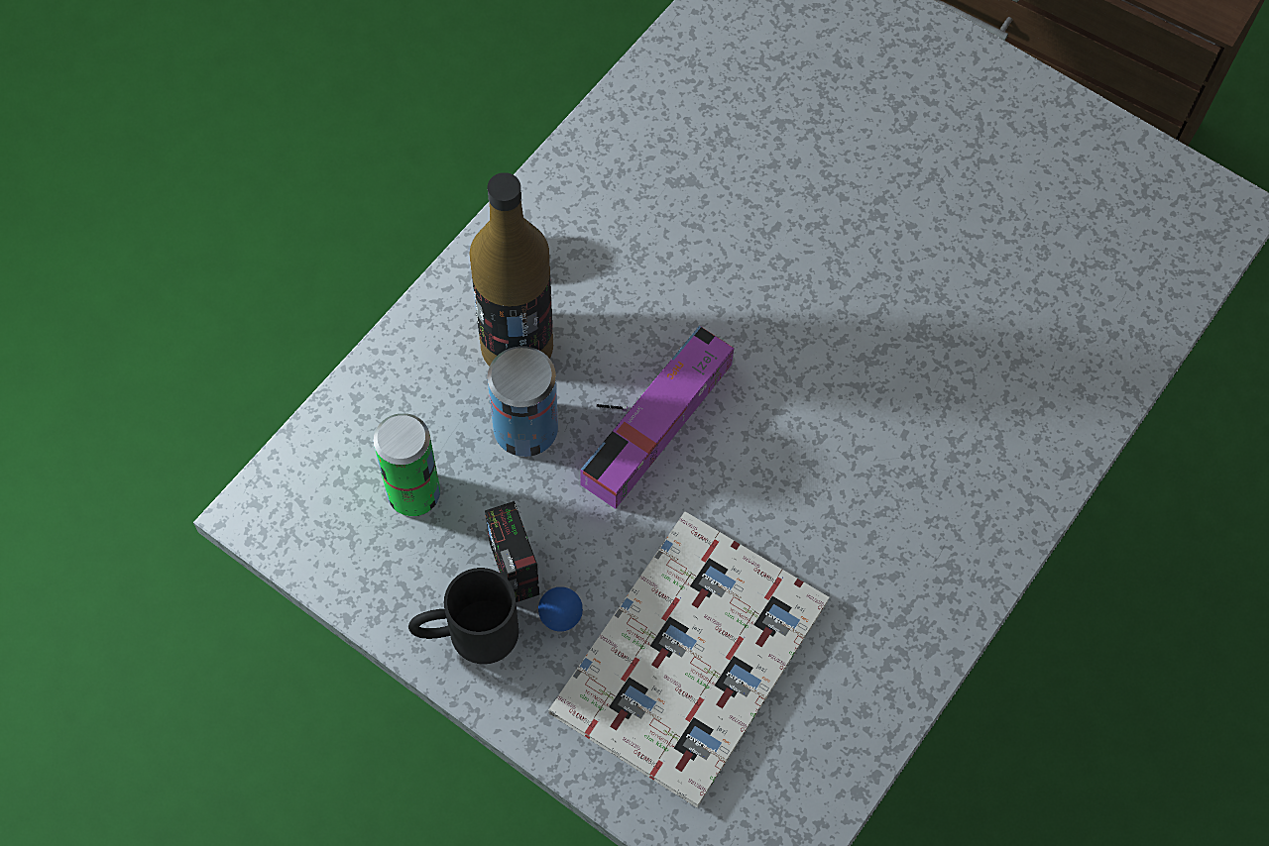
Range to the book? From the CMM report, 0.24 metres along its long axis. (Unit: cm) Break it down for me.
Physical span: about 24.0 cm (your figure)
Endpoints: (622, 760), (754, 553)
Apparent span = sqrt((754 - 622)^2 + (760 - 553)^2) = 246 px
Focal length: about 1830 px
Distance from the camera = focal length * physical span / apparent span = 1830 * 24.0 / 246 = 178.5 cm
